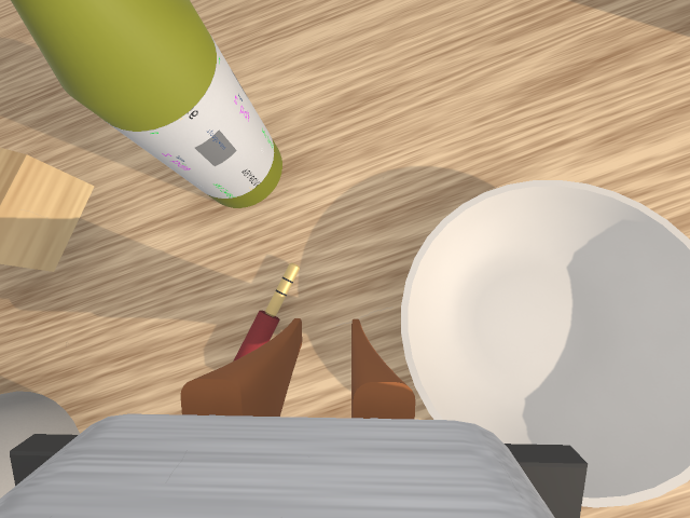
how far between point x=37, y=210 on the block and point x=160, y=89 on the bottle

14.1 centimeters

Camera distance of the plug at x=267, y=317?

15 centimeters

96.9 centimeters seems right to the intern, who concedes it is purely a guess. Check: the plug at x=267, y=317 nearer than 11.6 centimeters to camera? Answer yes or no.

no

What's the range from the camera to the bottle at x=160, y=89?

9.3 centimeters

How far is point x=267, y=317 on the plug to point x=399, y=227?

8.5 centimeters

